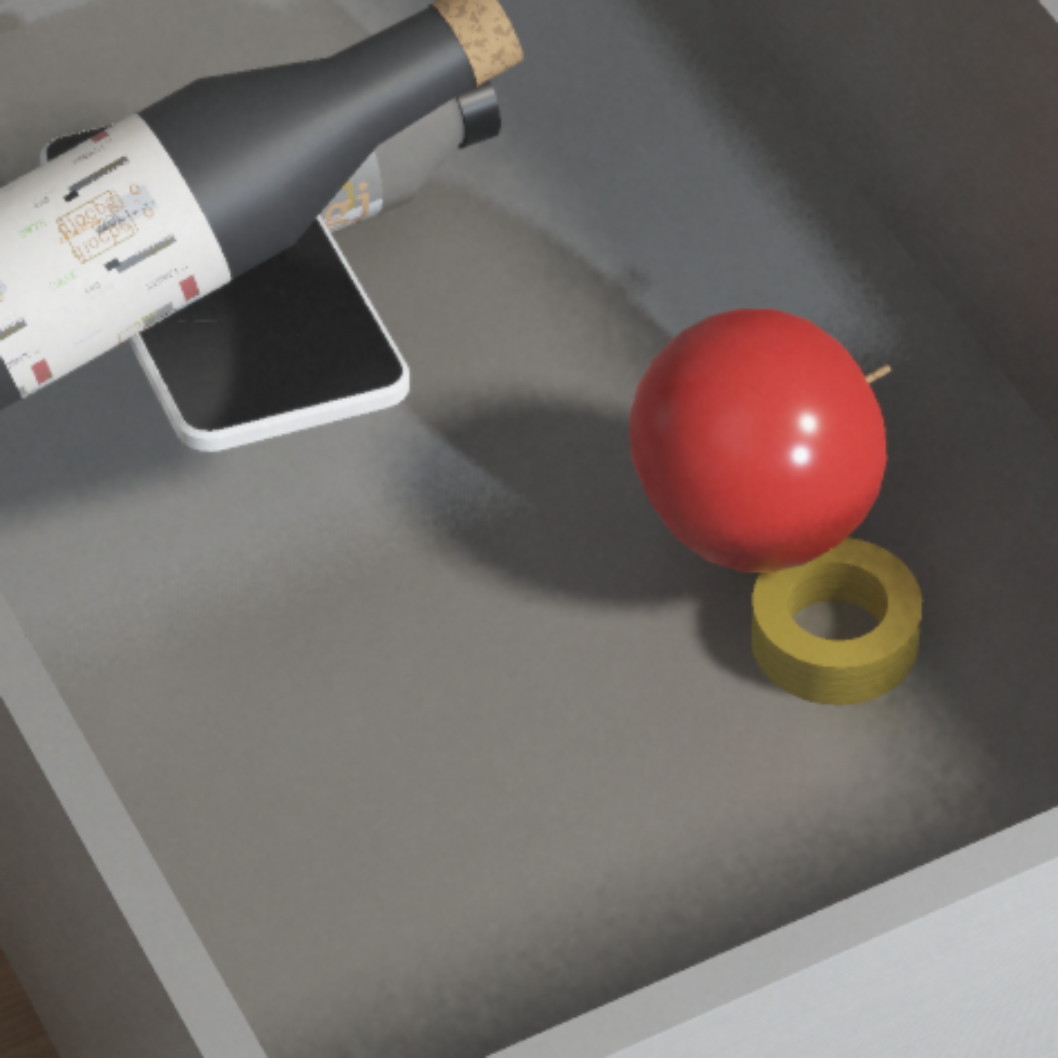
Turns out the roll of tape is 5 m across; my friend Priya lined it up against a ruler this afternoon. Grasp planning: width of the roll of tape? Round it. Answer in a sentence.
That 5 m doesn't fit this picture. I'd estimate 5 centimeters.

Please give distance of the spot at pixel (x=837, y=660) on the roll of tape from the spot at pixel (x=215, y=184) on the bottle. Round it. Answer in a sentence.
I get 24 centimeters.

